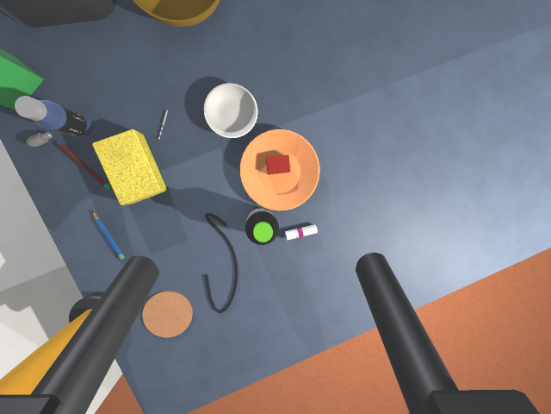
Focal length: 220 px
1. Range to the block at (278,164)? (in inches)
16.8
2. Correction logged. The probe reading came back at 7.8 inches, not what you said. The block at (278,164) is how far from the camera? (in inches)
7.8
